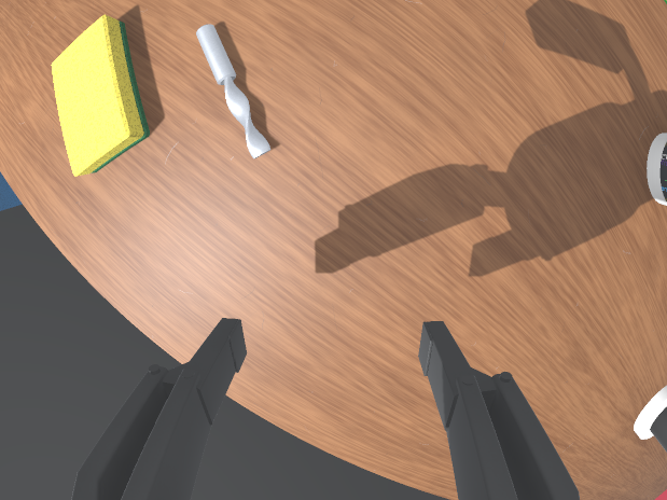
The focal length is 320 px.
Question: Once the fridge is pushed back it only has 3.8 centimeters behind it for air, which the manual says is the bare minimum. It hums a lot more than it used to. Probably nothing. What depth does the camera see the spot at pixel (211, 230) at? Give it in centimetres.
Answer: 19.3 centimeters

